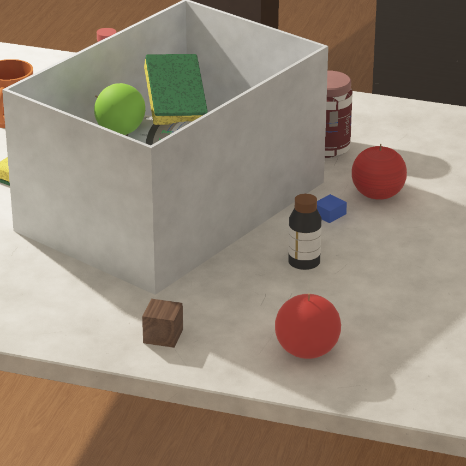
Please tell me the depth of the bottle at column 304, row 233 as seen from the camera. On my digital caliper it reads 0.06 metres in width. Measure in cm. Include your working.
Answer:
True span = 6.0 cm (as stated)
Endpoints: (288, 231), (321, 231)
Span in the image = 321 - 288 = 33 px
Focal length ≈ 1700 px
Depth = focal length * true span / span in the image = 1700 * 6.0 / 33 = 309.1 cm
